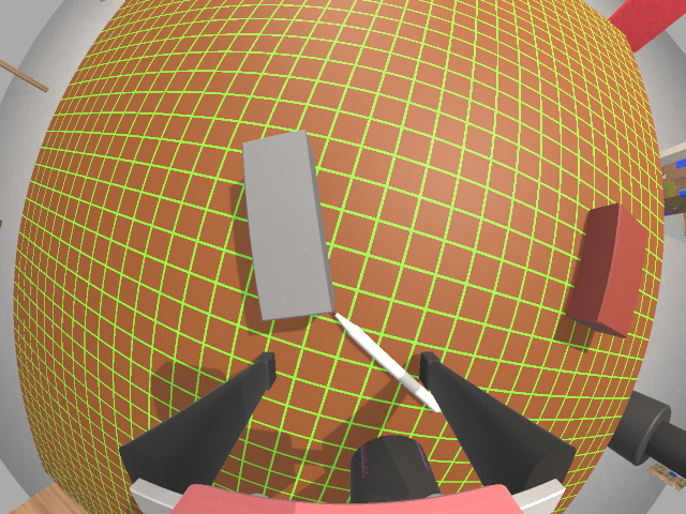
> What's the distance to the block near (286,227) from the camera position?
Approx. 127 millimetres
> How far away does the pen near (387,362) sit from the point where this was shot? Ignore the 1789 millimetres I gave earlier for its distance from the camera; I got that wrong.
Approx. 154 millimetres
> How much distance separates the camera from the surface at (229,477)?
Approx. 161 millimetres
